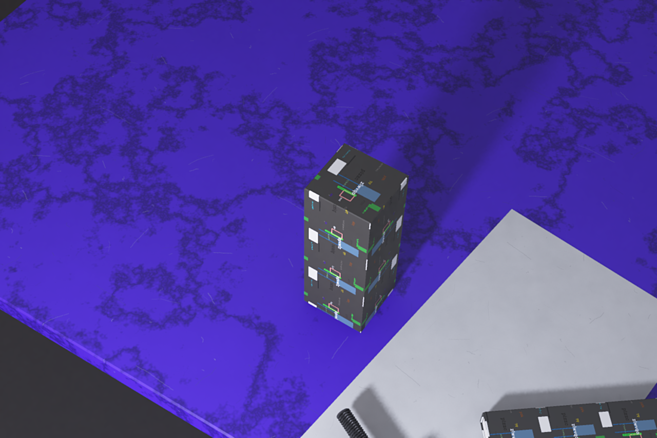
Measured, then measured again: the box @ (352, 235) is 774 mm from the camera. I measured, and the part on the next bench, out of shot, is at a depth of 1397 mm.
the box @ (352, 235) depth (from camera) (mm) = 774
